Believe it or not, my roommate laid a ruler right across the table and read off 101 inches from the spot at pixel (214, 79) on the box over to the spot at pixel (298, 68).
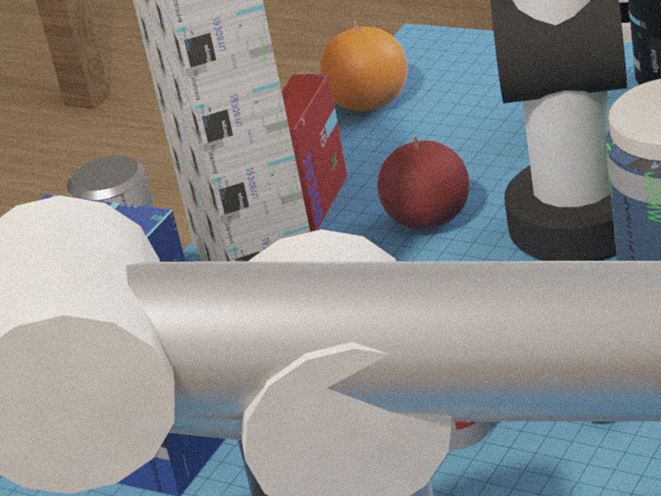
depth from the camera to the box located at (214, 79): 47 inches
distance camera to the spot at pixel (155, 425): 35 inches
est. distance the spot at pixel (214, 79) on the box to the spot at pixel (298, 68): 101 inches
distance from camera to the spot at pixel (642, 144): 47 inches
